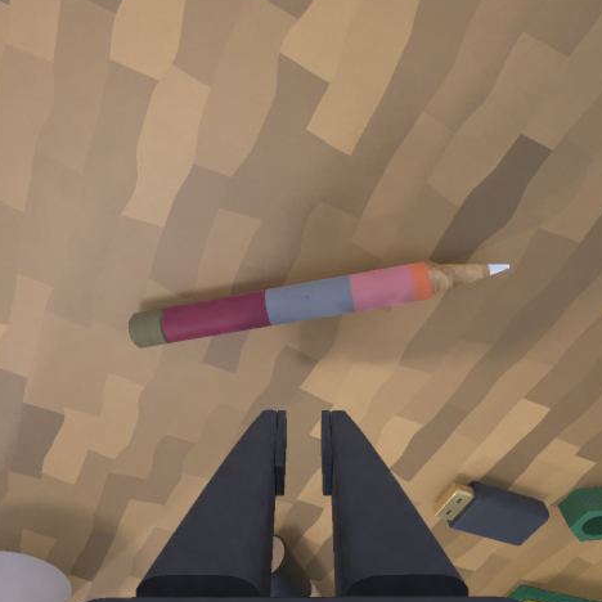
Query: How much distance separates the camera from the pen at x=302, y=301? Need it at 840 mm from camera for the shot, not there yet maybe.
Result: 132 mm
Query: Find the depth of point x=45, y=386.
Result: 163 mm
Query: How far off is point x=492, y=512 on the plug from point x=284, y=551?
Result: 84 mm
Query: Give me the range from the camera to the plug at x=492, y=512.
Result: 183 mm
